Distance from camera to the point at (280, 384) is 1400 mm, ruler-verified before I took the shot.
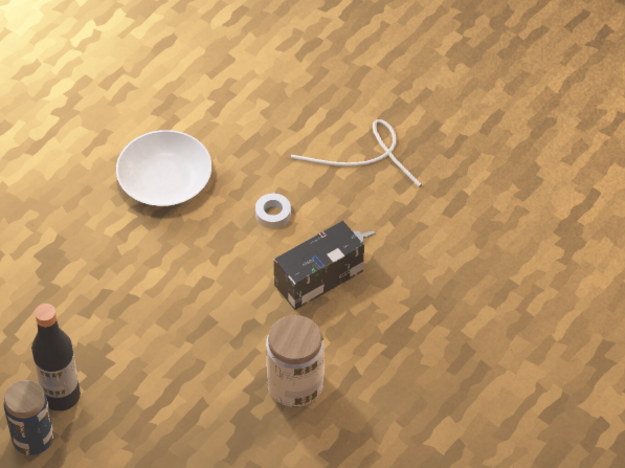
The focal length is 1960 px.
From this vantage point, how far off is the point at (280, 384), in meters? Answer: 1.4 metres
